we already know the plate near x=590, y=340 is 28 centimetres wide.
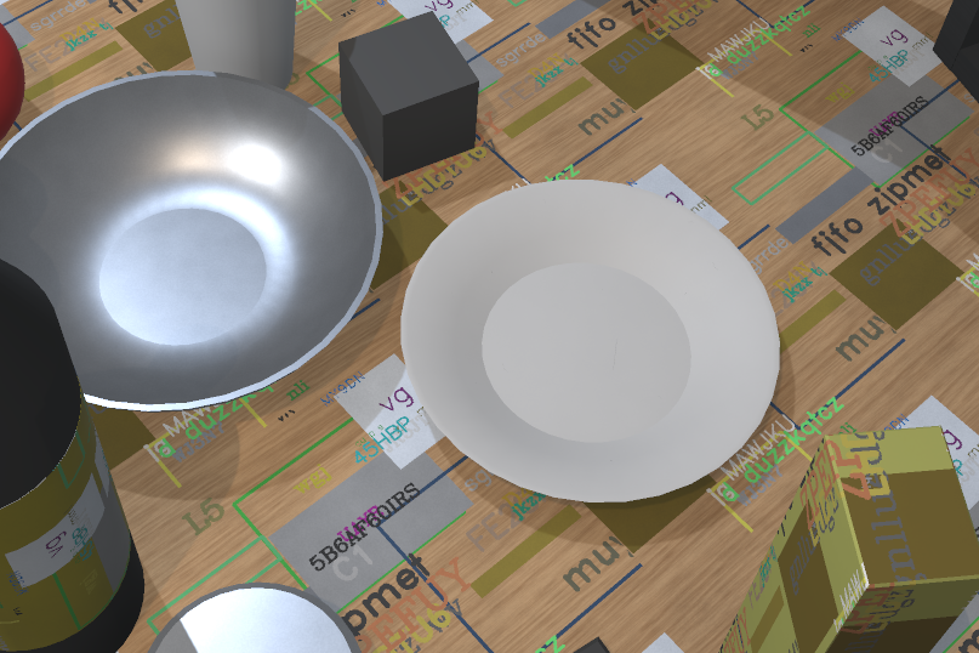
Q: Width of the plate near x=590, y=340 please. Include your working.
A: Physical size = 28.0 cm (your figure)
Answer: 28.0 cm
